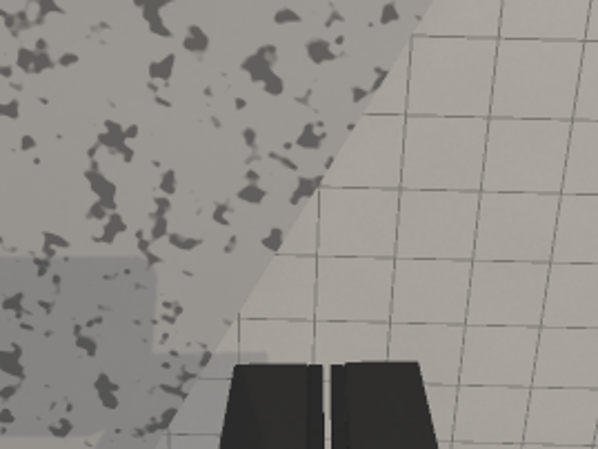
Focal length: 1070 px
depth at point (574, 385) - 18.6 cm.
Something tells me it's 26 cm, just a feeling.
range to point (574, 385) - 18.6 cm.
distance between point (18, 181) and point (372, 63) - 5.8 cm.
